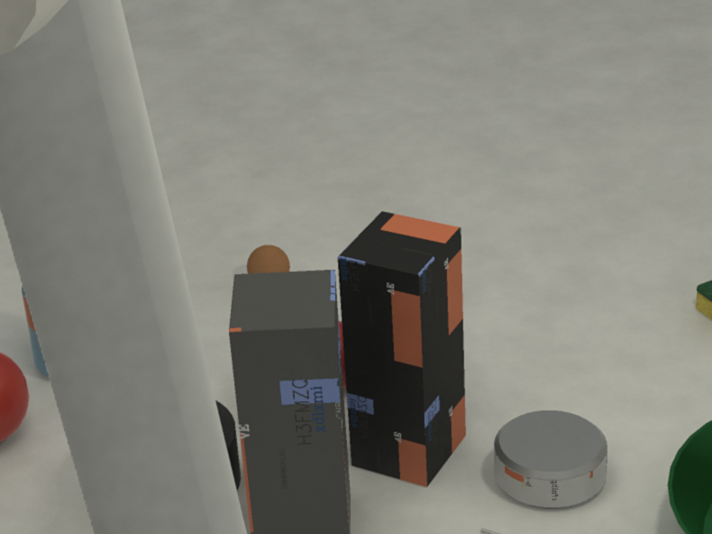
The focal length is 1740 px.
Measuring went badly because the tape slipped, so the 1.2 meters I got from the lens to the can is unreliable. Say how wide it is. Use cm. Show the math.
Distance ≈ 130.2 cm
Edge pixels: (494, 459), (607, 459)
Apparent size = 607 - 494 = 113 px
Physical size = distance × apparent size / focal length = 130.2 × 113 / 1740 = 8.5 cm
